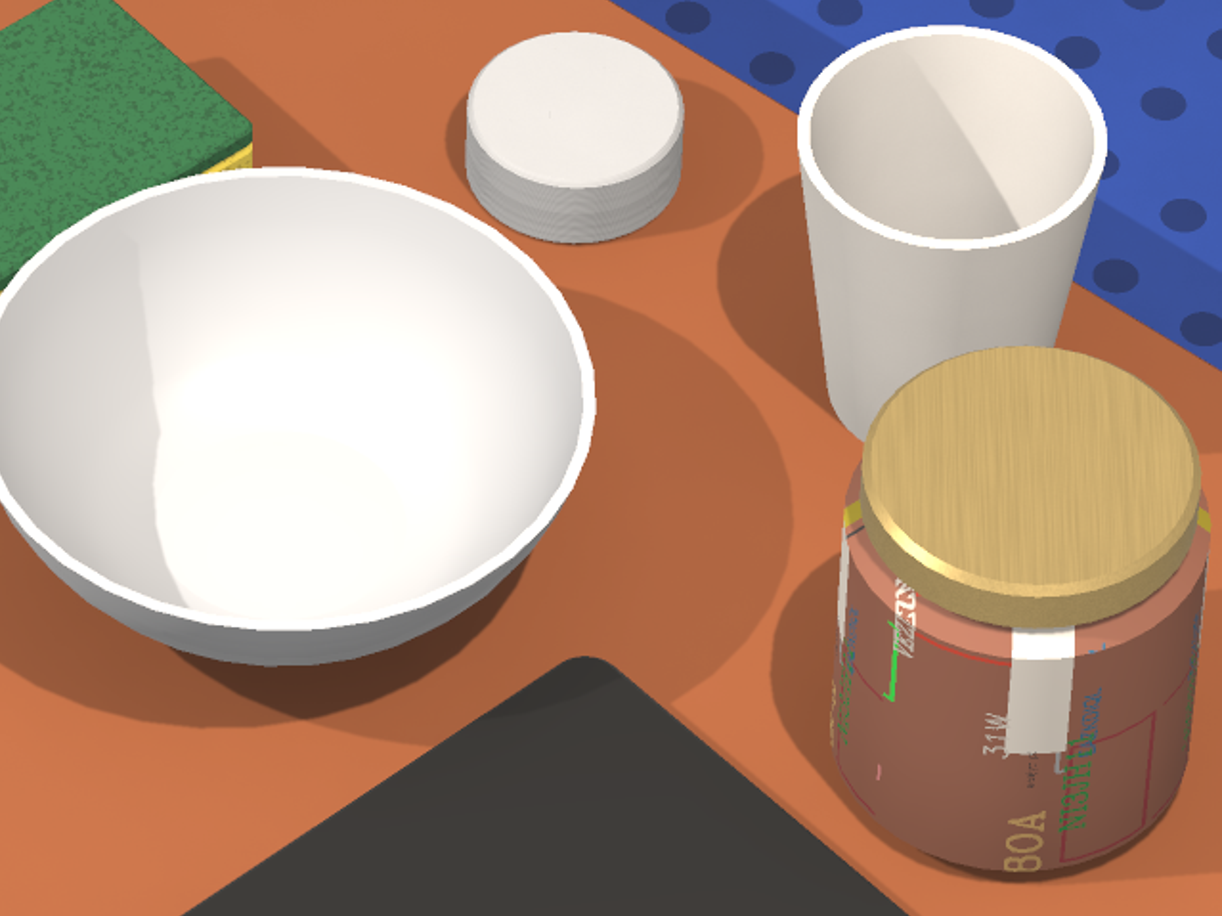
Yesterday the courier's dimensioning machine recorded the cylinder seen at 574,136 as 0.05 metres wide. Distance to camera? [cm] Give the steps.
Physical size ≈ 5.0 cm, as given
Endpoints: (468, 133), (682, 141)
Size in the image = √((682 - 468)² + (141 - 133)²) = 214 px
Focal length ≈ 11420 px
Distance = focal length · physical size / size in the image = 11420 · 5.0 / 214 = 266.8 cm
